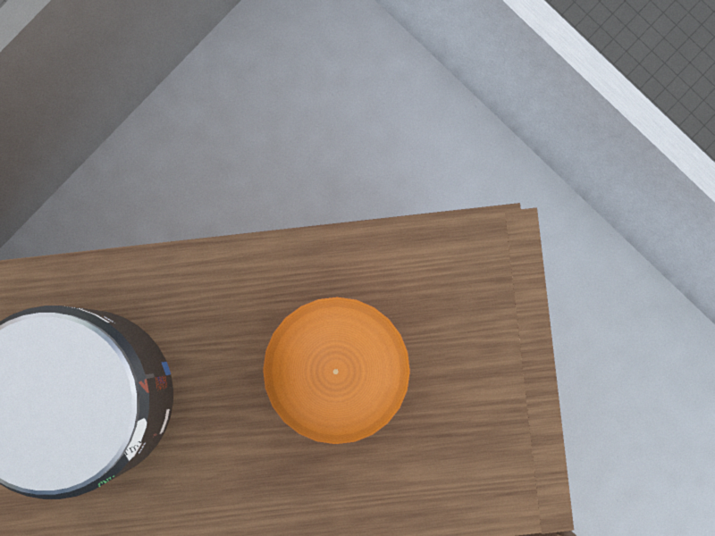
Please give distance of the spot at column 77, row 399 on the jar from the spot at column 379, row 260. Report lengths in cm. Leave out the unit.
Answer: 21.2
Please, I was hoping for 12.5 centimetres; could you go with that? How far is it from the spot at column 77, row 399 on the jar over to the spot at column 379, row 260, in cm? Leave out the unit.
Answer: 21.2
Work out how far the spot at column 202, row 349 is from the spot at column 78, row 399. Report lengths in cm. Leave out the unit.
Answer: 15.3
